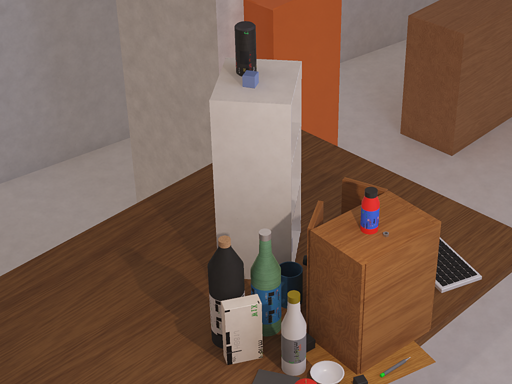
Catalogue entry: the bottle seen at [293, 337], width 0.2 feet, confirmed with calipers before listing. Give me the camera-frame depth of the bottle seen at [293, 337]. The depth is 8.1 feet.
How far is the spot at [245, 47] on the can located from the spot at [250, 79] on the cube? 0.3 feet
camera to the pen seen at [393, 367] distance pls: That's 8.3 feet.
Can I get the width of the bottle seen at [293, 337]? It's 0.2 feet.
